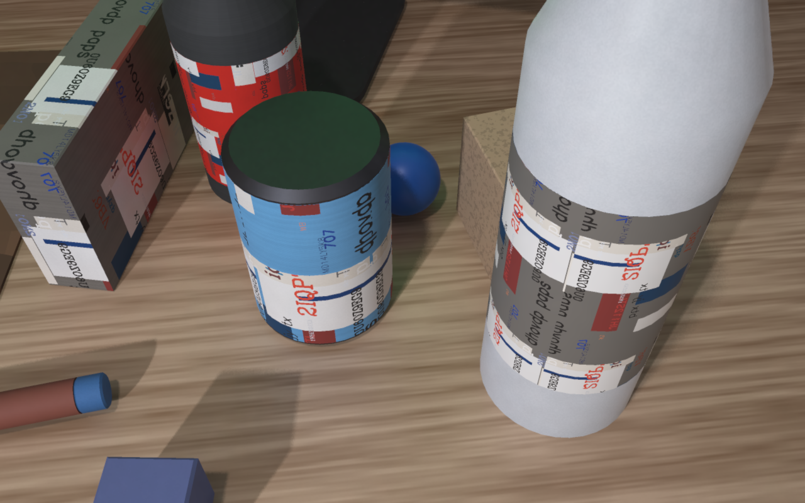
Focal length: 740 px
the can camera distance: 0.305 m
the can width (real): 0.07 m
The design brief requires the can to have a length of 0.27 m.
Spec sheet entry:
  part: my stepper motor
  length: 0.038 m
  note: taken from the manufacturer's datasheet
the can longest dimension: 0.125 m
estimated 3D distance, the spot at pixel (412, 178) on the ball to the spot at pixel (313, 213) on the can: 0.118 m
